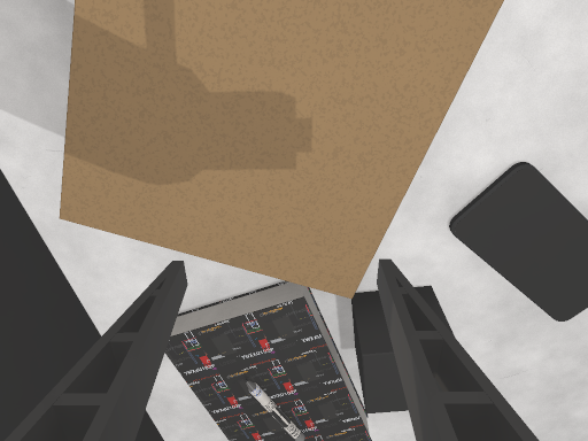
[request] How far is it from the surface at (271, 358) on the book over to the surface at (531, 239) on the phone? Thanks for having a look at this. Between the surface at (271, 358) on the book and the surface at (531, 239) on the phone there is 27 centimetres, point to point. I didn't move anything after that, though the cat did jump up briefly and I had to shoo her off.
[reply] 27 centimetres
